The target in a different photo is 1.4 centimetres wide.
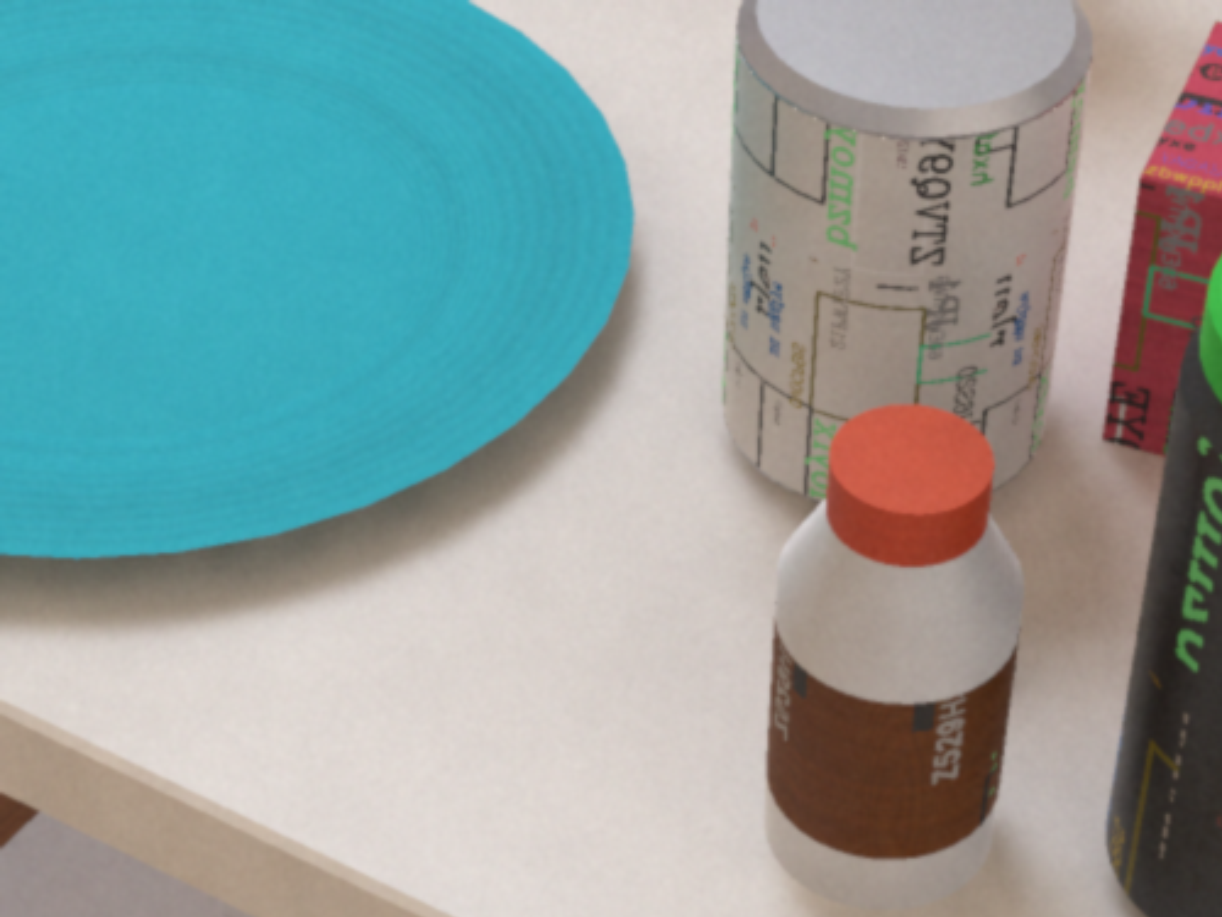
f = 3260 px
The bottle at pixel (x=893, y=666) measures 4.5 centimetres across.
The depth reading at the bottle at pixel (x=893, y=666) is 59.3 centimetres.
